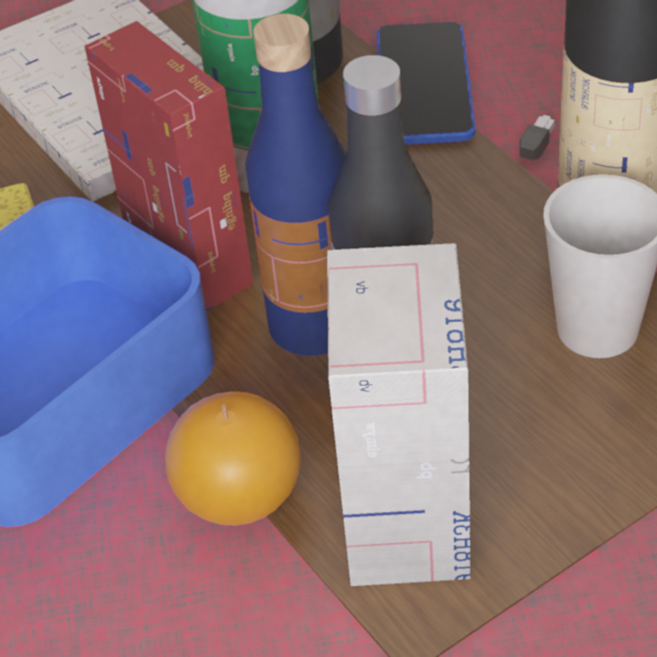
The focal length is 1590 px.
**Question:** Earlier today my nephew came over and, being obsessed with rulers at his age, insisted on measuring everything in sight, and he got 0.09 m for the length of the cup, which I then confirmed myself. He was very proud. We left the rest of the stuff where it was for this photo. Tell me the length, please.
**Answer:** From what you told me, 0.09 m.

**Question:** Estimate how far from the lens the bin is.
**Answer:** It's 0.814 m away.

